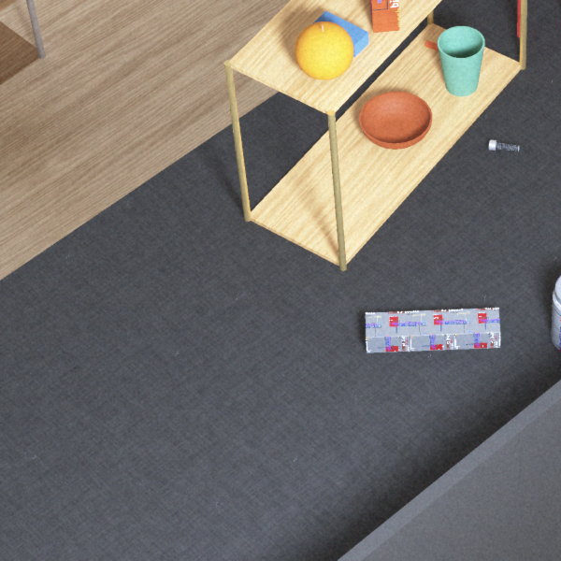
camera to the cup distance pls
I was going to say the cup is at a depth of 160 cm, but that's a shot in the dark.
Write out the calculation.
Physical span: about 6.1 cm
Opposite edges: (440, 61), (481, 61)
Span in pixels = 481 - 440 = 41 px
Focal length: about 2150 px
Depth = focal length * physical span / span in pixels = 2150 * 6.1 / 41 = 319.9 cm
